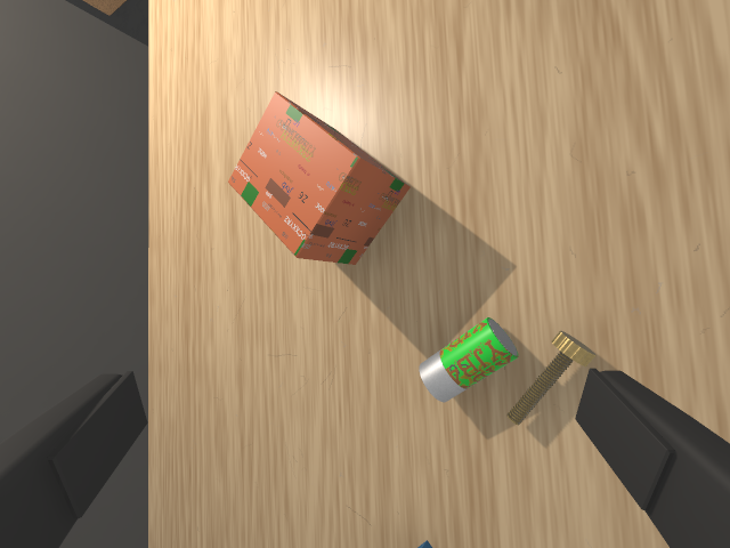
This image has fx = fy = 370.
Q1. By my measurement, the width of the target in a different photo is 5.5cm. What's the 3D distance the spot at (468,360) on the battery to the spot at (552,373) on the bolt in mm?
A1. about 42 millimetres

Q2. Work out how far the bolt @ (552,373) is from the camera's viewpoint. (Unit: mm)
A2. about 187 millimetres

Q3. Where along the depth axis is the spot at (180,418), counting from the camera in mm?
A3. about 371 millimetres

